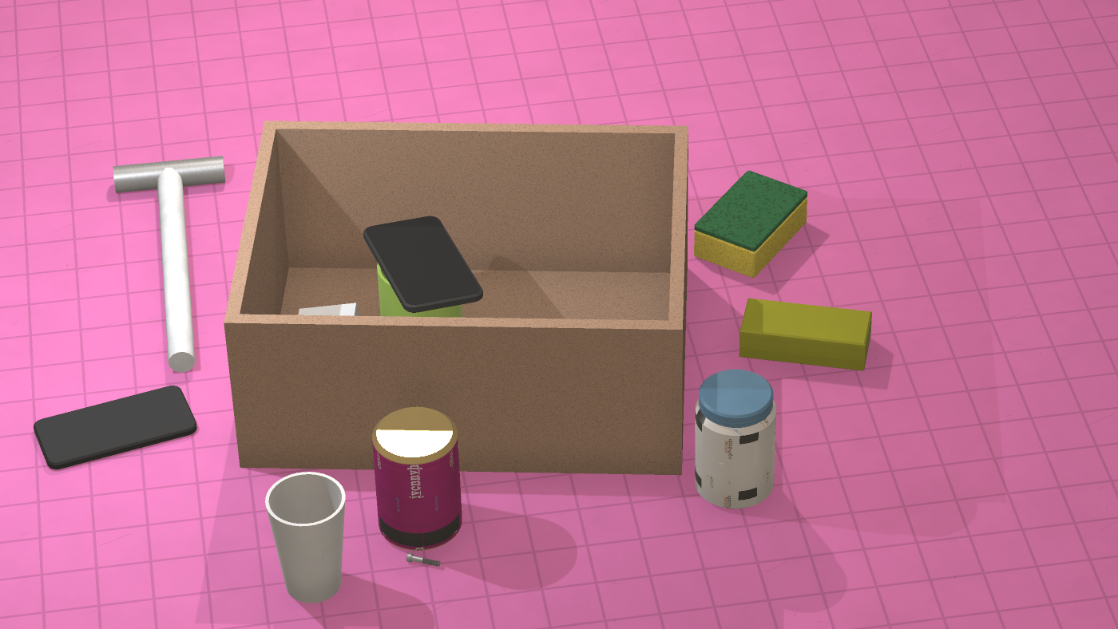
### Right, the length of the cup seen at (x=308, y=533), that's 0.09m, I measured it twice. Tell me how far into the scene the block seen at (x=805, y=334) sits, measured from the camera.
2.39m

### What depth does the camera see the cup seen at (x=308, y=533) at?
2.17m

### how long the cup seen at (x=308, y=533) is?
0.09m

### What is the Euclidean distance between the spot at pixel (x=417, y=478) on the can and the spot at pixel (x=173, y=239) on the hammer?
0.4m

